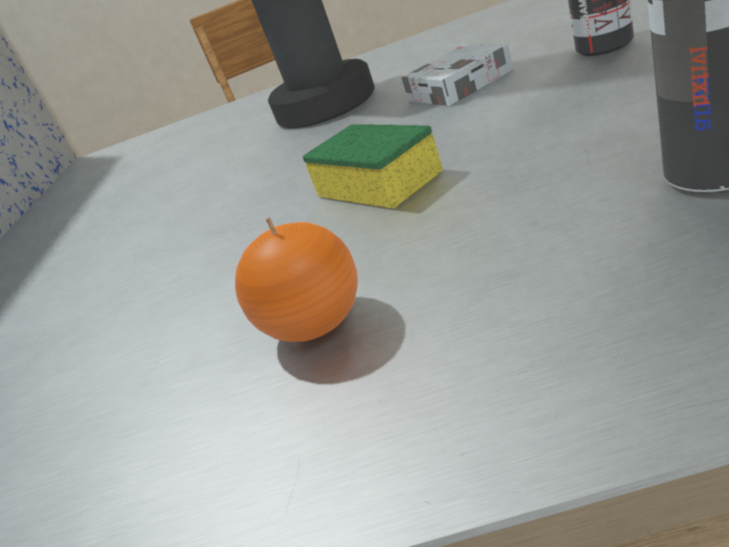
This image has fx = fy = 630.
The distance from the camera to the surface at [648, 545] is 1027mm.
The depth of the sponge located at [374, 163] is 441mm.
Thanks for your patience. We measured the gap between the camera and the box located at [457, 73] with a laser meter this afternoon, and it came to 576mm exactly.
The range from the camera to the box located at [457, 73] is 576mm.
